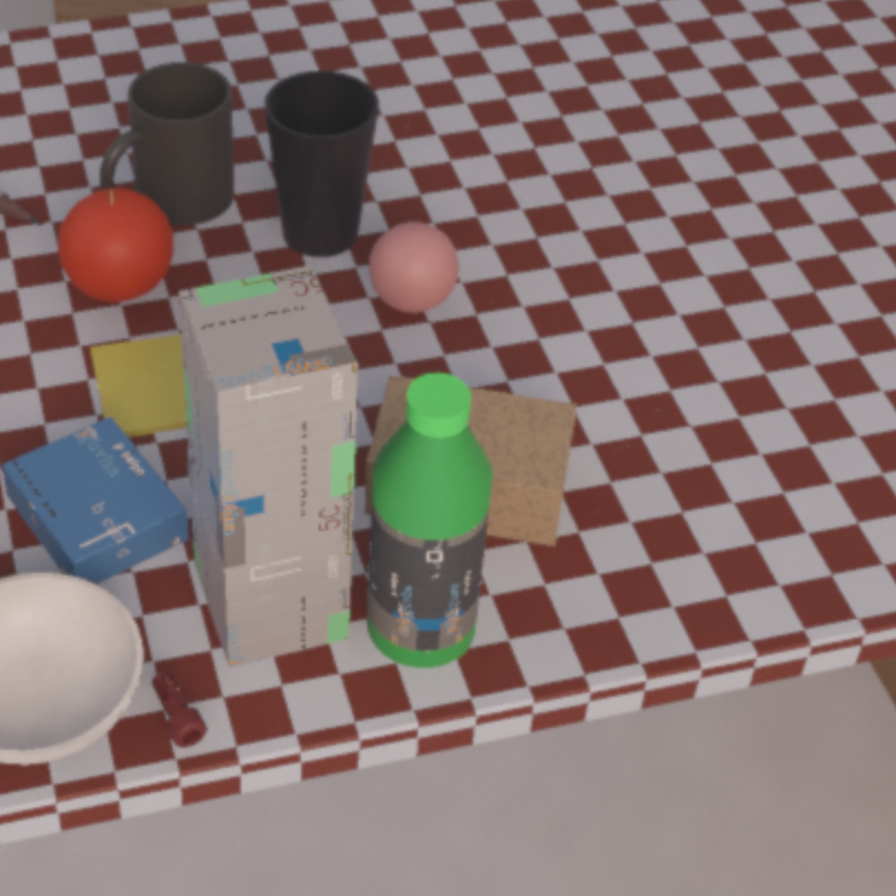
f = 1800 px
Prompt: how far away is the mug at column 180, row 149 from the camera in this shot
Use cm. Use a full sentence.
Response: The scene depth at the mug at column 180, row 149 is 116.5cm.

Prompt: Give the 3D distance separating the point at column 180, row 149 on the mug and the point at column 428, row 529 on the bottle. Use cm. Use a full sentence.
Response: Measured in 3D, the distance from the point at column 180, row 149 on the mug to the point at column 428, row 529 on the bottle is 39.2cm.

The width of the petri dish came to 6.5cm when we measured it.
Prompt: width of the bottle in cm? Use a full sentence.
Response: The width of the bottle is 5.5cm.

